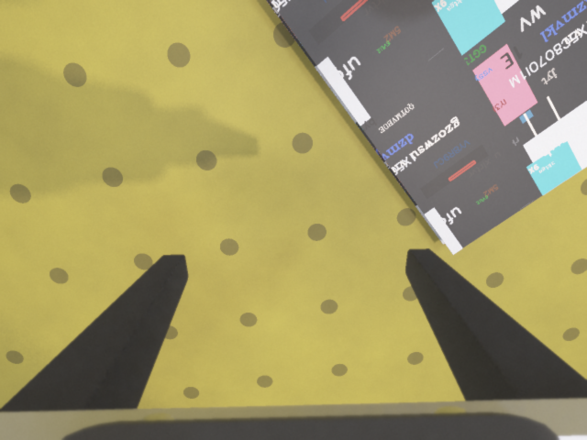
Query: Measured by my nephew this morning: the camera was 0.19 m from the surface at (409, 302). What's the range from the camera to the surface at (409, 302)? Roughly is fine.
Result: The stated value is 0.19 m.
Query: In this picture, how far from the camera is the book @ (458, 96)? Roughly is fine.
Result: The camera is 0.14 m from the book @ (458, 96).
